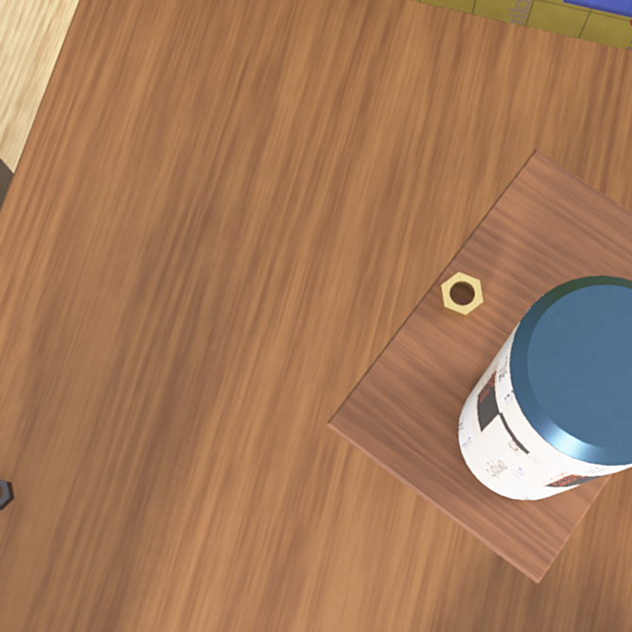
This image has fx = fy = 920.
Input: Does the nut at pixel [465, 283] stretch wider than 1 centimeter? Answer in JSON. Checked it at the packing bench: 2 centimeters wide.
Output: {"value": true}
